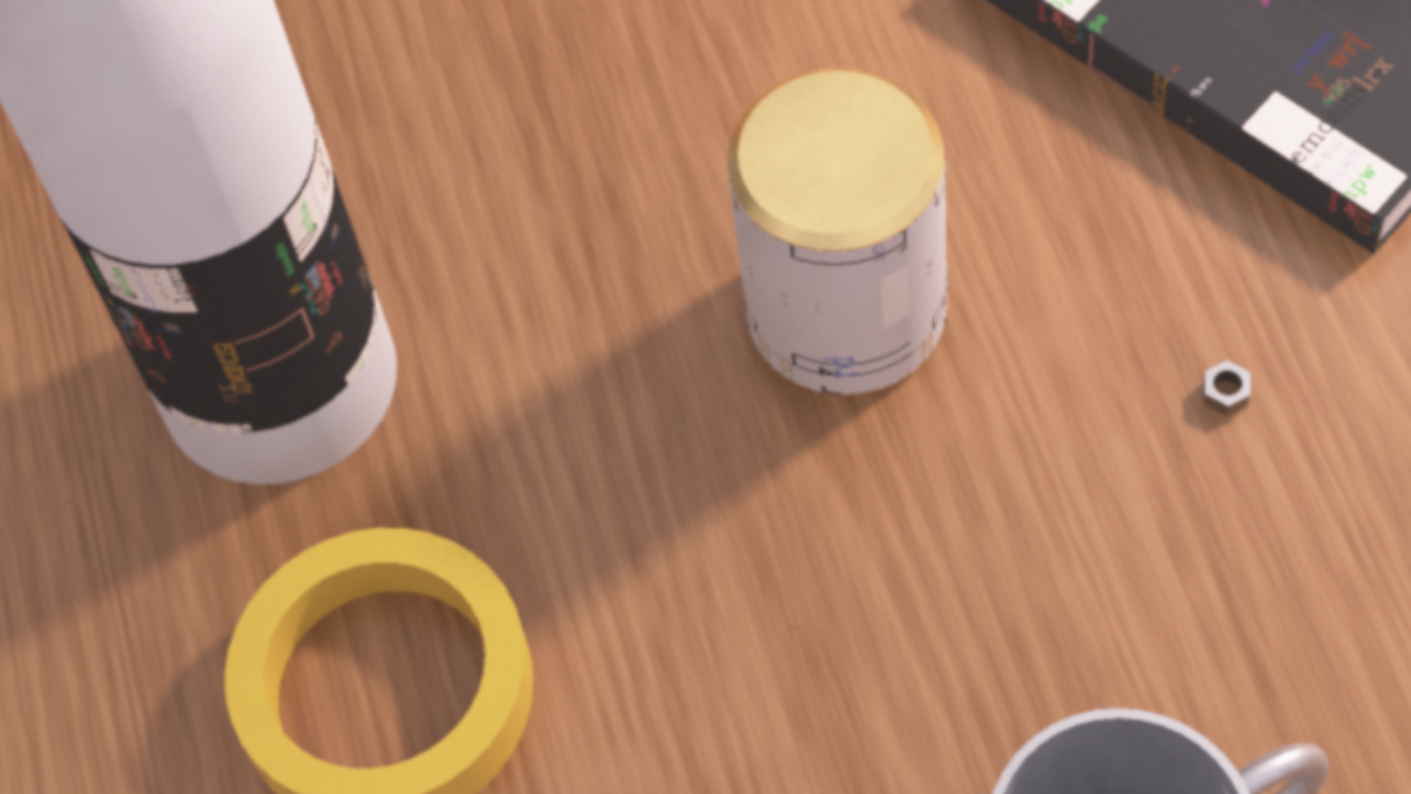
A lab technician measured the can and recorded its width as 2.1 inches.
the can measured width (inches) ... 2.1
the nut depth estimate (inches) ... 31
